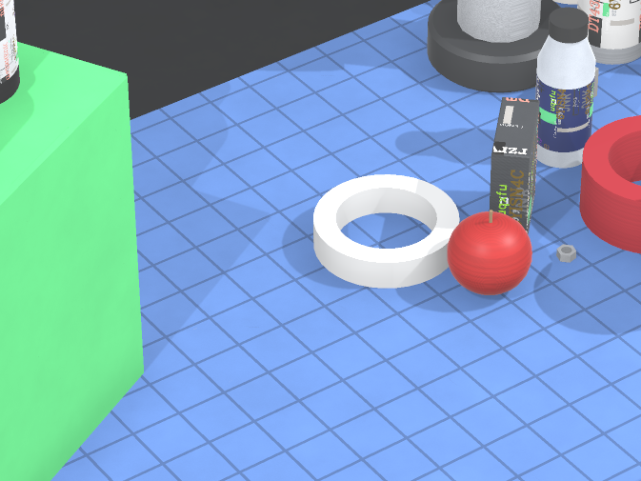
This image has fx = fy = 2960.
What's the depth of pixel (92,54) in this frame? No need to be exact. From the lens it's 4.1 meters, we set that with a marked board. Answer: 4.1 meters
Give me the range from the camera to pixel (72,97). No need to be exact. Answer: 1.9 meters
